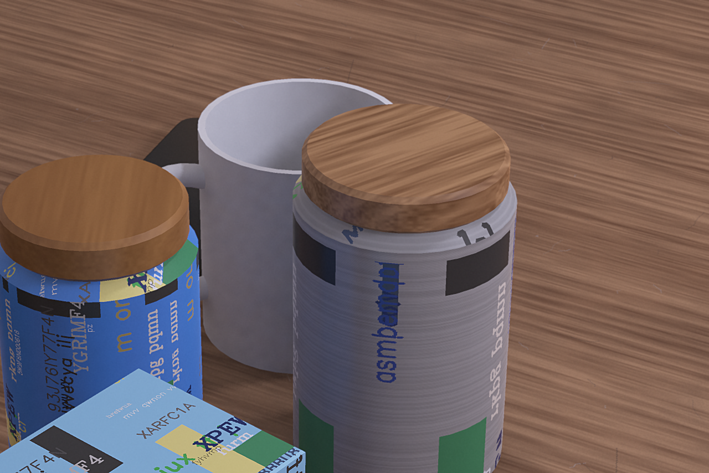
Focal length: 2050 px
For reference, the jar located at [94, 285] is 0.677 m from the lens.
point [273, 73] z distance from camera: 1.122 m
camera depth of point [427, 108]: 0.782 m
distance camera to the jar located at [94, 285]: 0.677 m
